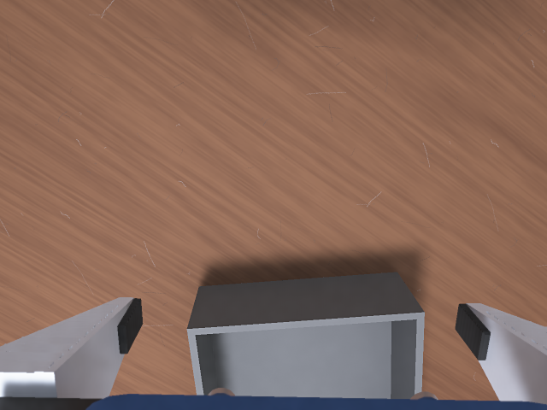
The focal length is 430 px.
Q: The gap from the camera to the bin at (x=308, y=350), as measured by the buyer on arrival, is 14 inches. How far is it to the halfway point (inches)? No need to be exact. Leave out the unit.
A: 7
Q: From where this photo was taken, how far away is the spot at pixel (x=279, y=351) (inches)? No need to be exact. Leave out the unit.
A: 14
